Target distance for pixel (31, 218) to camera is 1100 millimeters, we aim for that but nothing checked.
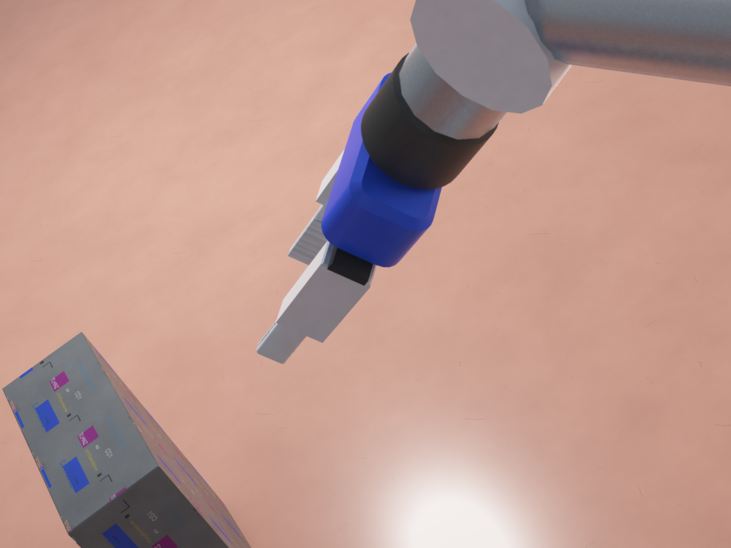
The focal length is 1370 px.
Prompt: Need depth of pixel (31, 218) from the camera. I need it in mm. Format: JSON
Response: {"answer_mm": 1444}

